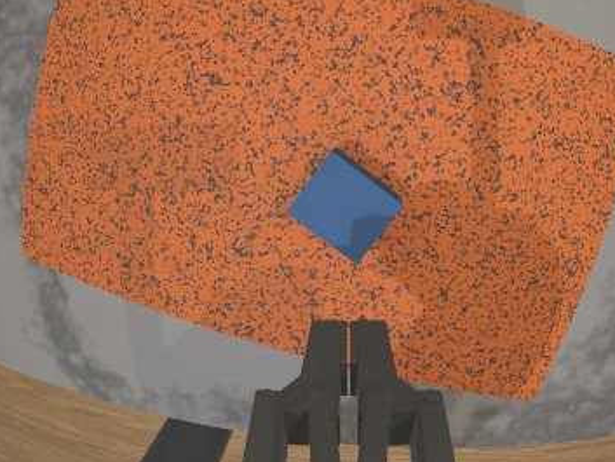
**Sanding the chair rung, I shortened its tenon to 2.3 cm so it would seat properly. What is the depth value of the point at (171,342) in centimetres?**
31.4

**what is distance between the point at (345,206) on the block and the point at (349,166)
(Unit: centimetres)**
2.2

